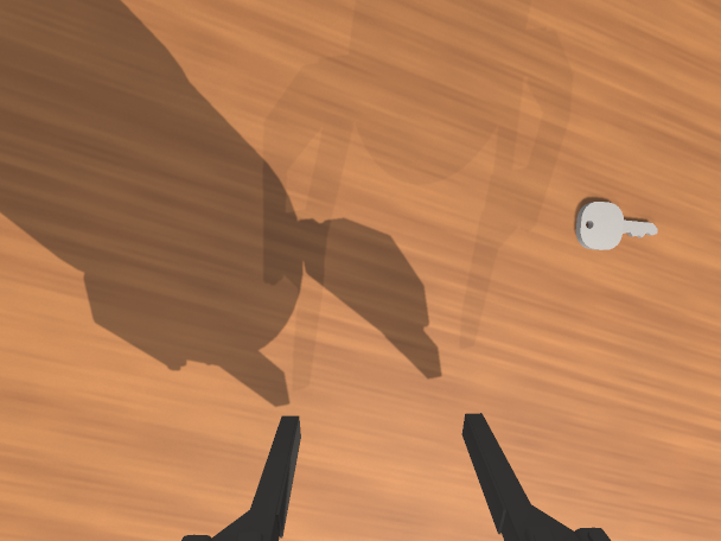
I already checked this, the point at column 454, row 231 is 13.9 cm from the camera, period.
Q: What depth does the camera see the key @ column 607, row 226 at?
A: 14.6 cm.
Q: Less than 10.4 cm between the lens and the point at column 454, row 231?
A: No.
